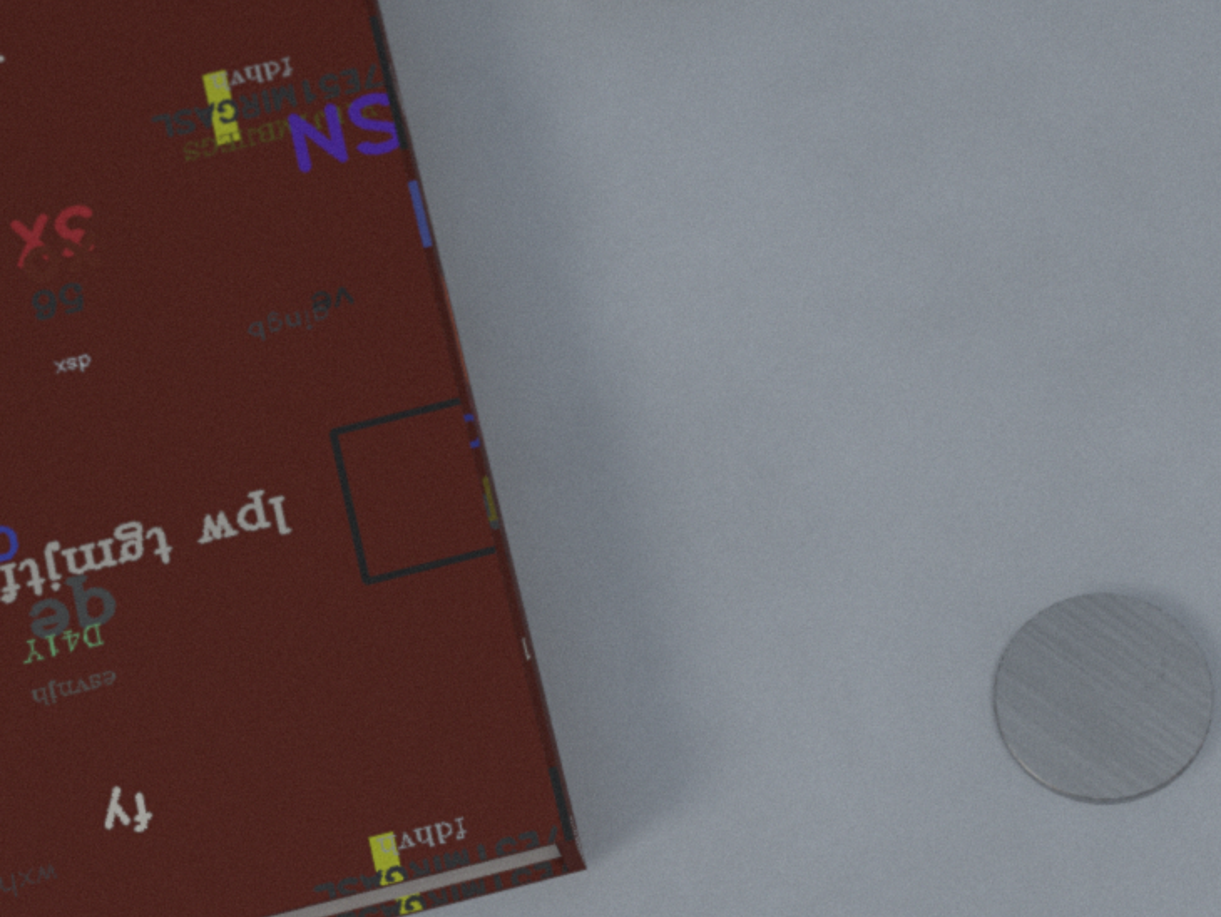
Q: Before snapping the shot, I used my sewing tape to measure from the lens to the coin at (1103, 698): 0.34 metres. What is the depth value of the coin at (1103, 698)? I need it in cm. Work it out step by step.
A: Distance ≈ 34.0 cm (from the question)
So the depth is 34.0 cm.
